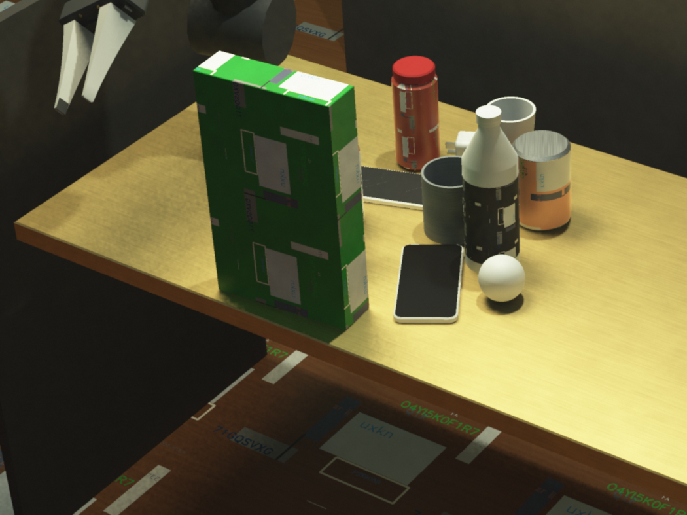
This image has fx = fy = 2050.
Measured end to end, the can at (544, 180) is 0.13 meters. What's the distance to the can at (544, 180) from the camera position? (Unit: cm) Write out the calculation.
Real span = 13.0 cm, as given
Endpoints: (541, 130), (541, 230)
Span in pixels = 230 − 130 = 100 px
Depth = focal length × real span / span in pixels = 2050 × 13.0 / 100 = 266.5 cm
